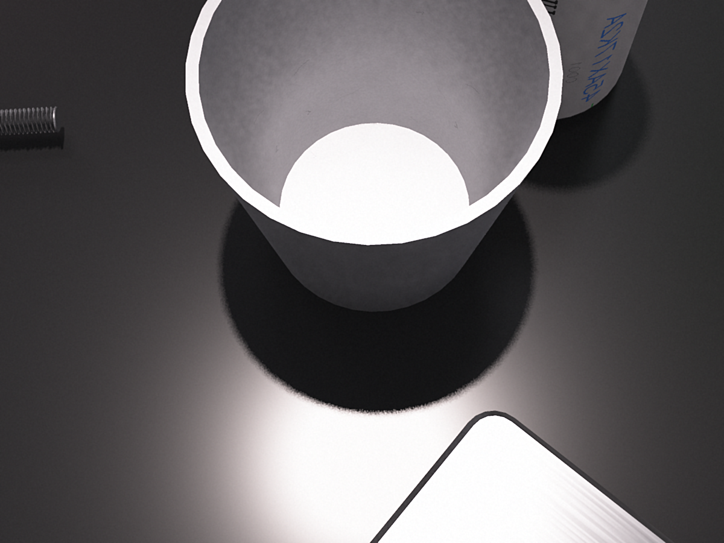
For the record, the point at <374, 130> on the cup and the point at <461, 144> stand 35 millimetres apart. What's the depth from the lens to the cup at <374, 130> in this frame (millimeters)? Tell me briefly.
The camera is 456 millimetres from the cup at <374, 130>.
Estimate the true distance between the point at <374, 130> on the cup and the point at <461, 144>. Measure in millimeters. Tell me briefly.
It comes to 35 millimetres.
